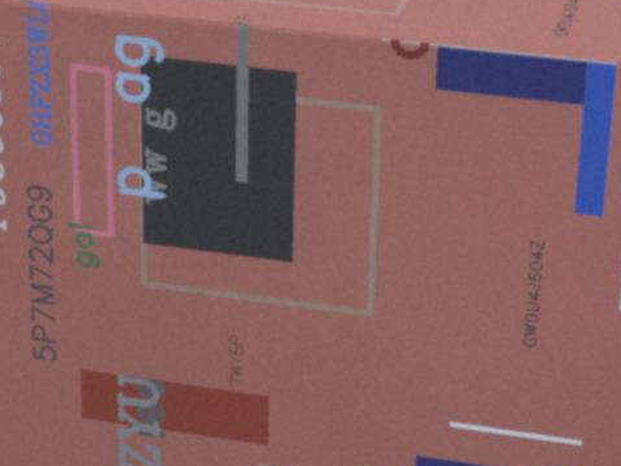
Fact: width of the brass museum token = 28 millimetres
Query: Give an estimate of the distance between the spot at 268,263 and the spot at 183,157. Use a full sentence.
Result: As the crow flies, the spot at 268,263 to the spot at 183,157 is 31 millimetres.
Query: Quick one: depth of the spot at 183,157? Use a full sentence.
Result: The spot at 183,157 sits 476 millimetres from the camera.
